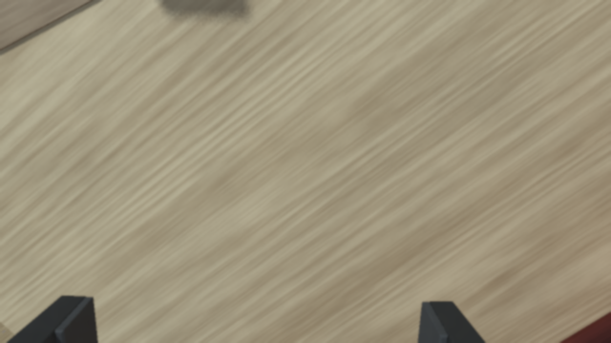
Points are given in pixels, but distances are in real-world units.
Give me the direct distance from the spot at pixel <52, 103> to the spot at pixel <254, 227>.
13.6 cm
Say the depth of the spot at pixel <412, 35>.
23 cm
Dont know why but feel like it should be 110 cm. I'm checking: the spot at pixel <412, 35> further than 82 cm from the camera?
no
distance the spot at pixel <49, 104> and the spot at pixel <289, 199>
14.9 cm
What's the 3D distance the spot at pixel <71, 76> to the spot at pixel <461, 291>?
27.1 cm
